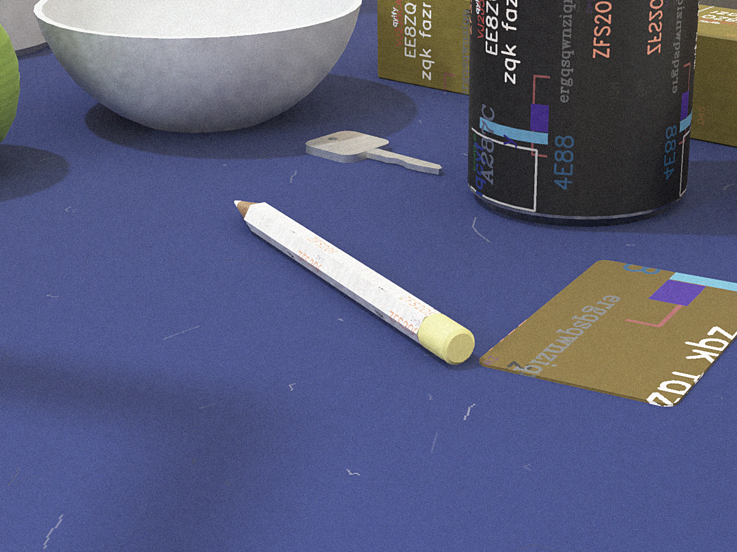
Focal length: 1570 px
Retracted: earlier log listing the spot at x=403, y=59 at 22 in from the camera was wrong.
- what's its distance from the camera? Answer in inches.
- approximately 26.7 in
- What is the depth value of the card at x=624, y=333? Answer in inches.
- approximately 16.8 in
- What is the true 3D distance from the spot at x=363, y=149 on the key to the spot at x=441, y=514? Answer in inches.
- approximately 10.3 in
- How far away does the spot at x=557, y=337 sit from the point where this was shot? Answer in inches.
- approximately 16.7 in
